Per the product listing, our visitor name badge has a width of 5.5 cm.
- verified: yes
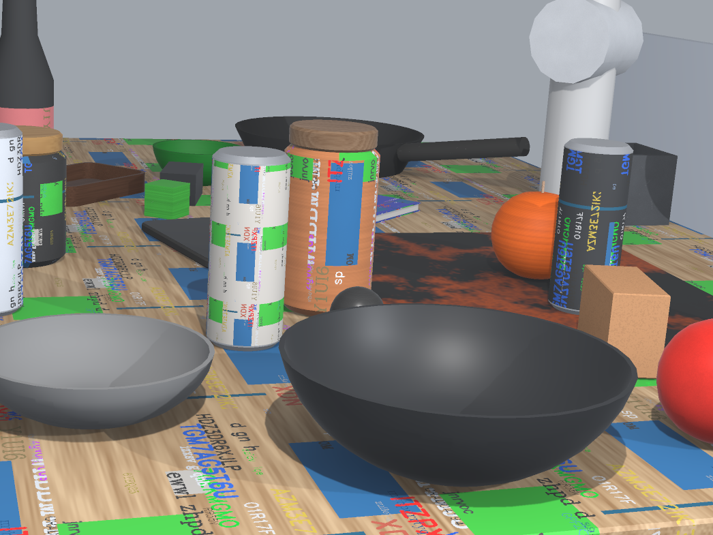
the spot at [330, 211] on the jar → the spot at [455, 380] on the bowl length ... 20.3 cm
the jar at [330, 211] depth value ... 92.4 cm
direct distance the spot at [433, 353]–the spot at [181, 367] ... 15.4 cm
